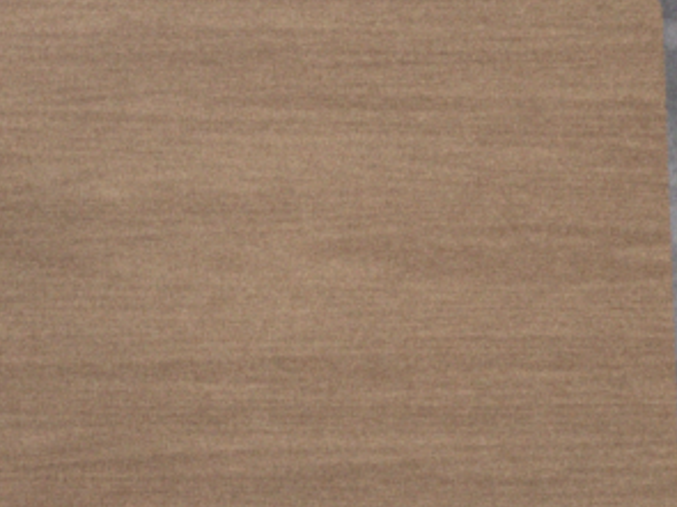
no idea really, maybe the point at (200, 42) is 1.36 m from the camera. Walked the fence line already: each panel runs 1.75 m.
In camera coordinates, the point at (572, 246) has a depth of 1.63 m.
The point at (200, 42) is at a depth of 1.69 m.
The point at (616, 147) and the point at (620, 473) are 0.18 m apart.
